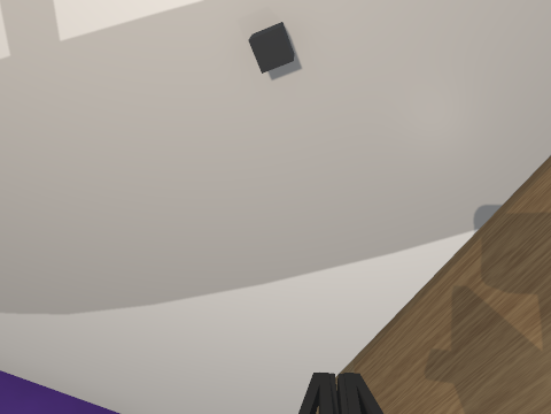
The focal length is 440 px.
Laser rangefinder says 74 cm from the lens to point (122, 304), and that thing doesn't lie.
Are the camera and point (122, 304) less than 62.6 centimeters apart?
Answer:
no
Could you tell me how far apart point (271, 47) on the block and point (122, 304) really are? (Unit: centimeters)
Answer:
49.4
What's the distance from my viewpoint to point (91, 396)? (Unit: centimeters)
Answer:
87.2
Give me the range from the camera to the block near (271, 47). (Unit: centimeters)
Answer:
47.8
